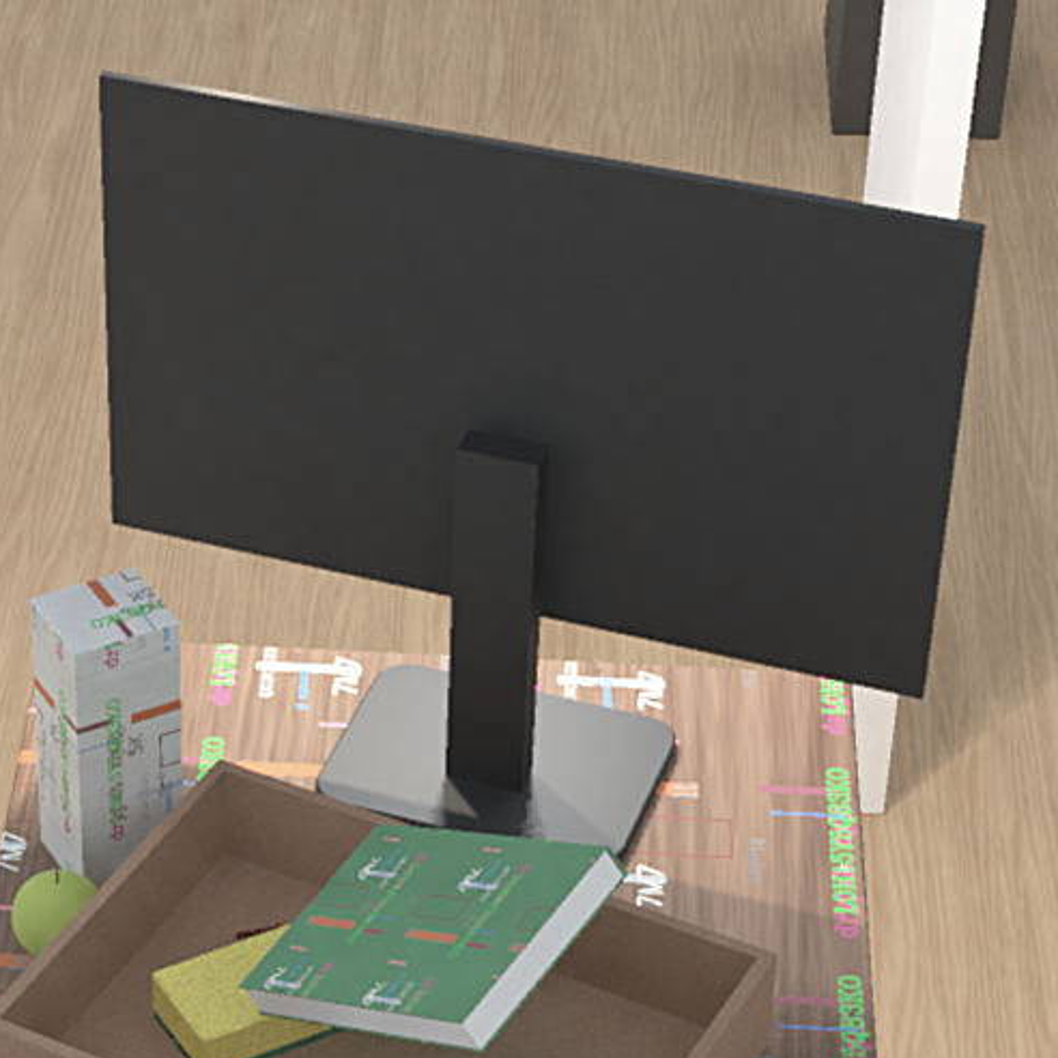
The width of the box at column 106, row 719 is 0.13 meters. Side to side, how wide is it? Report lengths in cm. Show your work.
Physical size ≈ 13.0 cm, as given
Answer: 13.0 cm
